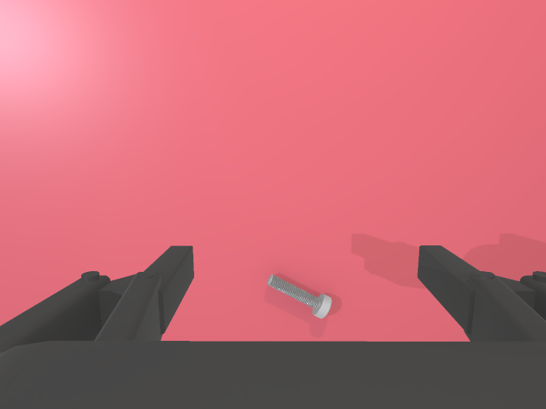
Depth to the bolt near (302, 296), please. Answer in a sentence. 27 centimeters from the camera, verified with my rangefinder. Relative to the camera, the bolt near (302, 296) sits at a depth of 27 centimeters.
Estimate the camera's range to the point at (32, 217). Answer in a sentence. The depth of the point at (32, 217) is 27 centimeters.
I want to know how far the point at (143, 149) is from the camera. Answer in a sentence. The point at (143, 149) has a depth from the camera of 26 centimeters.
